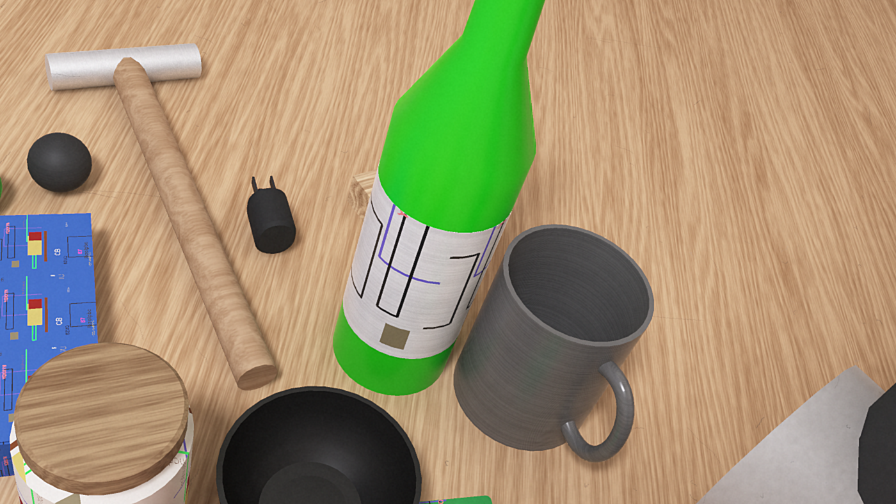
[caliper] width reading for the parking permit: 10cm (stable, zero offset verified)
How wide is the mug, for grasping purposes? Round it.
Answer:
9cm or so.
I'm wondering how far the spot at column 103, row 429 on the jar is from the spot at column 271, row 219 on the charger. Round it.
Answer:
Approximately 24cm.
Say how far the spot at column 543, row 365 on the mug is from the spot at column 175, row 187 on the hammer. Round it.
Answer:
Roughly 28cm.
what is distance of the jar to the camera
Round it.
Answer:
Maybe 37cm.
